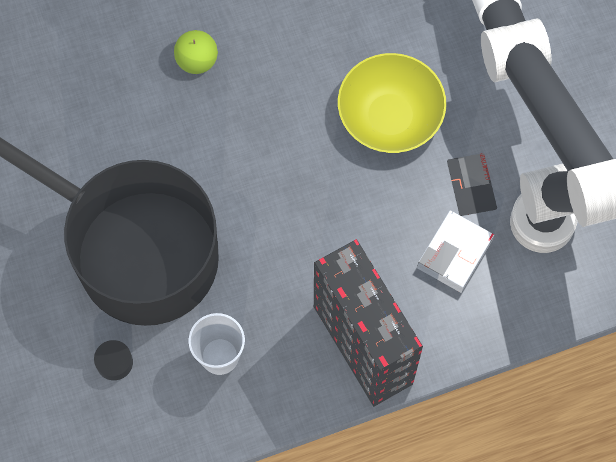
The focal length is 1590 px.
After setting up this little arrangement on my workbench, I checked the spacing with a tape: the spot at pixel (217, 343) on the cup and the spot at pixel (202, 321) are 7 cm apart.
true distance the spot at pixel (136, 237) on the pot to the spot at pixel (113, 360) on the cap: 17 cm.
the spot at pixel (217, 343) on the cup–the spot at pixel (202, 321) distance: 7 cm.
